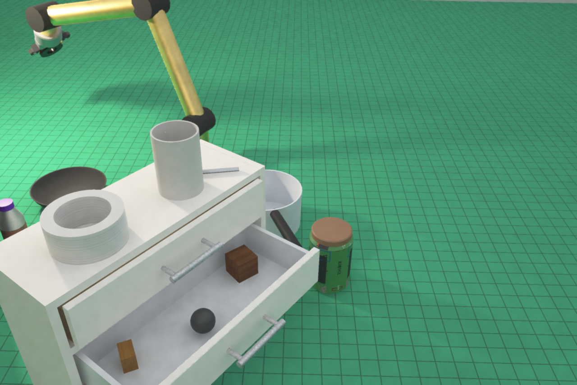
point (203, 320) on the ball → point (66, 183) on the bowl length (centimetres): 73.3
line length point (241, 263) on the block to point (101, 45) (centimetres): 174.3
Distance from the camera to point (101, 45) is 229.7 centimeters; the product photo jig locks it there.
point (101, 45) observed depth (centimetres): 229.7
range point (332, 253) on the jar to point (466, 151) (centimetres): 75.6
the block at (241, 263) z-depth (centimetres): 91.5
